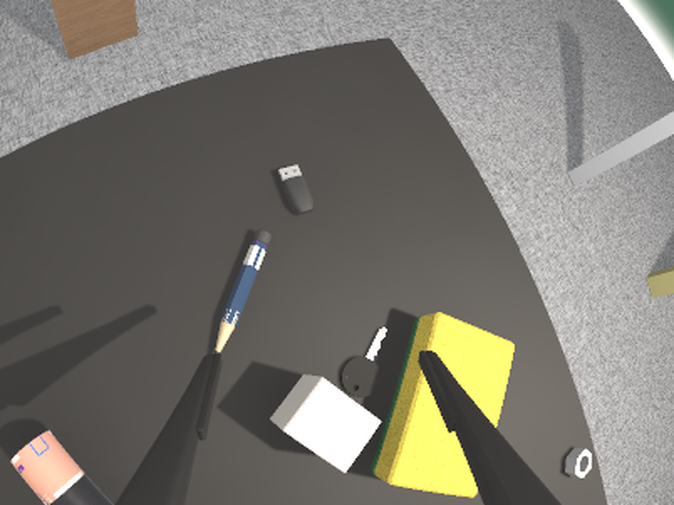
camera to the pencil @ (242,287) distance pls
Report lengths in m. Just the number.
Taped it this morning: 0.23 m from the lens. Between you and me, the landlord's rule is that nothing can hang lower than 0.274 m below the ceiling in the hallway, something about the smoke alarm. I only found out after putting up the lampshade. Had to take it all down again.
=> 0.23
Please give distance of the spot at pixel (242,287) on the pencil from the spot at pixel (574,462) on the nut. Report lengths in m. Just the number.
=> 0.325
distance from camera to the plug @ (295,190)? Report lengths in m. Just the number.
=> 0.259
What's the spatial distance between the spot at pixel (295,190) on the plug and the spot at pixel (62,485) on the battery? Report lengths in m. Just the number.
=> 0.23
